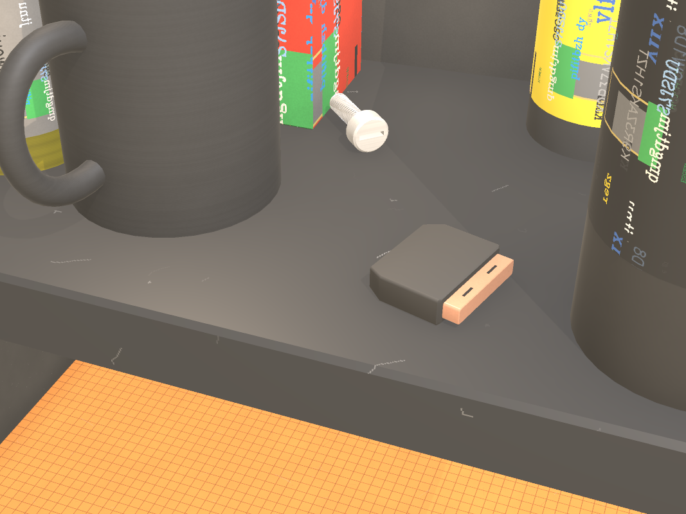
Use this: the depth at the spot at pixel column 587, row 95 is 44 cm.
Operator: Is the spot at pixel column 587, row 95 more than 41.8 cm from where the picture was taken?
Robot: Yes.
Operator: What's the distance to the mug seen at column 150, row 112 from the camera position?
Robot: 37.6 cm.
